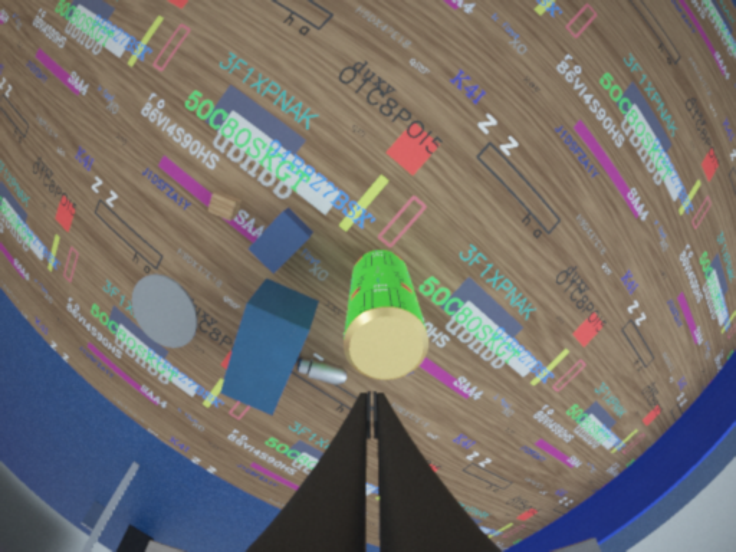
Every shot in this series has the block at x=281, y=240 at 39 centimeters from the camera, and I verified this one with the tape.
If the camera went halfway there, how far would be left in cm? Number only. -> 19.5
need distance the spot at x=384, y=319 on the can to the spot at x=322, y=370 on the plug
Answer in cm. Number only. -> 23.1
